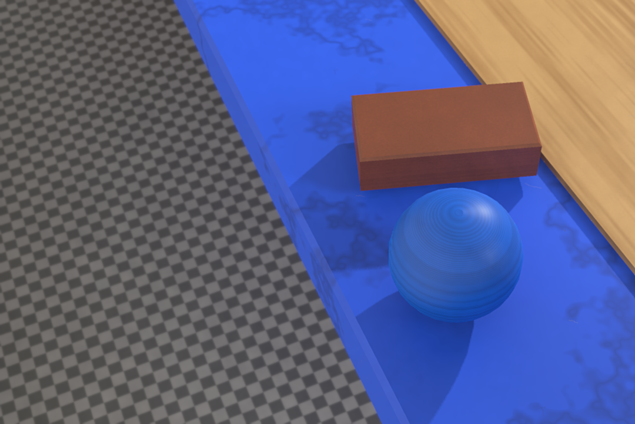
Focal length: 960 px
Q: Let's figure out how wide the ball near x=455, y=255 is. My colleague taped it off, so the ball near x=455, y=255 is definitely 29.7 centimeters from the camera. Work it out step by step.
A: Distance from the camera: about 29.7 cm (given)
Opposite edges: (388, 255), (522, 255)
Apparent size = 522 - 388 = 134 px
Actual size = distance from the camera * apparent size / focal length = 29.7 * 134 / 960 = 4.1 cm
